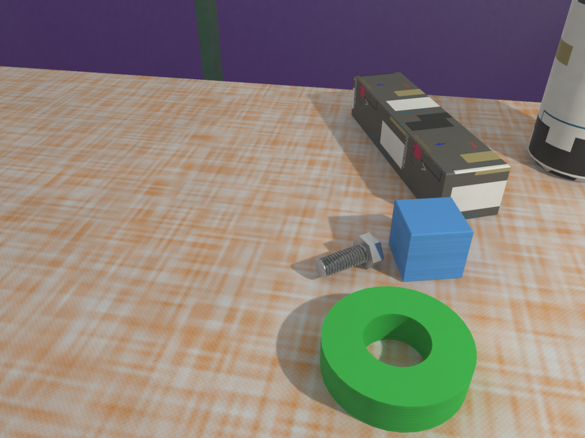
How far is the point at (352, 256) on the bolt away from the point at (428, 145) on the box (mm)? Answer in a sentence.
The segment joining the point at (352, 256) on the bolt and the point at (428, 145) on the box has a length of 110 millimetres.

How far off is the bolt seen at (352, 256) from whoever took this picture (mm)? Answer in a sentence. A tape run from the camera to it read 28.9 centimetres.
The bolt seen at (352, 256) has a depth from the camera of 289 millimetres.

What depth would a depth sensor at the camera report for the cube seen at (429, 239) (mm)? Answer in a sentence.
The cube seen at (429, 239) has a depth from the camera of 272 millimetres.

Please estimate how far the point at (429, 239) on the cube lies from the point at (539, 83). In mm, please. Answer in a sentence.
The distance from the point at (429, 239) on the cube to the point at (539, 83) is 2542 millimetres.

